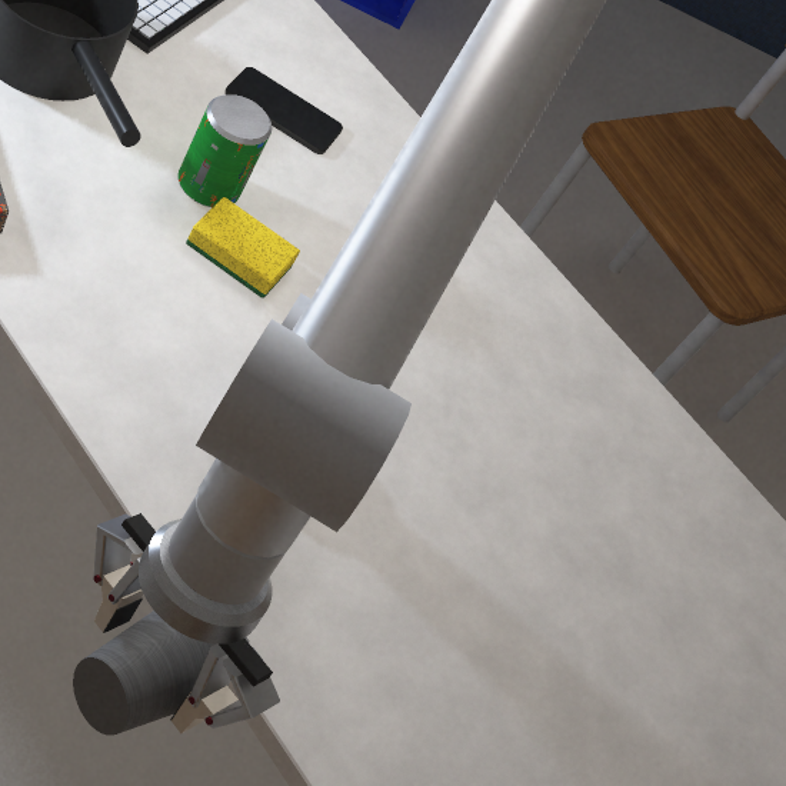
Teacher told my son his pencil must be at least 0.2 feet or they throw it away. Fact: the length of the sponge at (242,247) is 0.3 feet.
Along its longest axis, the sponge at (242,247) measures 0.3 feet.
